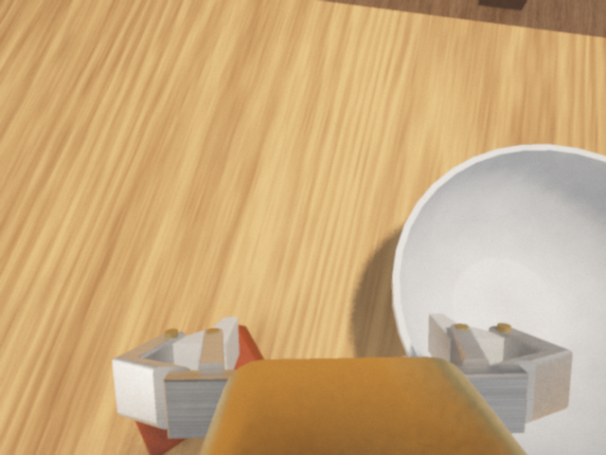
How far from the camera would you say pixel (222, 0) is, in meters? 0.315
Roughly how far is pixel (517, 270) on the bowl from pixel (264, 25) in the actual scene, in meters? 0.261
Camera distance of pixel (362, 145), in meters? 0.265
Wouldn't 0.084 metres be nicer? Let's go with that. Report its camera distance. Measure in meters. 0.265
